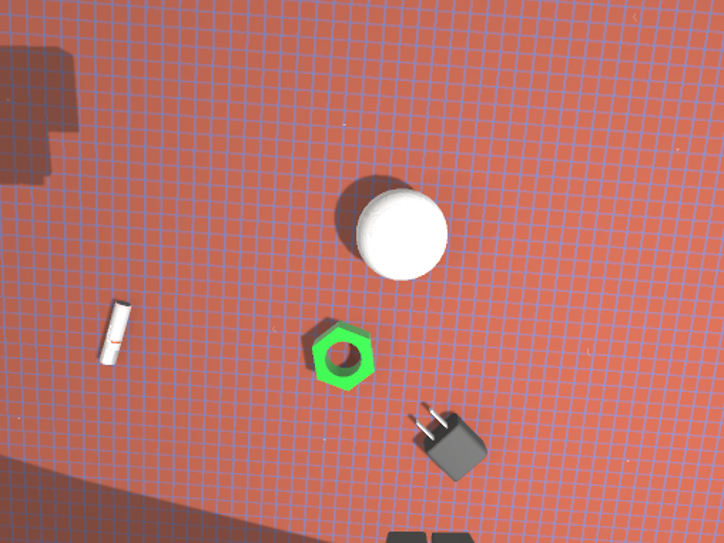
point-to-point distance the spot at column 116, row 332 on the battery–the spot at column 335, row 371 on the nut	0.151 m
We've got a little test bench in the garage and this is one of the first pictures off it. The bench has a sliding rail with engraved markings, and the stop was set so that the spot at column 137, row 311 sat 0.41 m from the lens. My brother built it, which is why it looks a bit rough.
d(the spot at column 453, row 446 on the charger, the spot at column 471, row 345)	0.07 m
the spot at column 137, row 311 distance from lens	0.41 m
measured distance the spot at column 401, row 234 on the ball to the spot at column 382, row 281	0.068 m
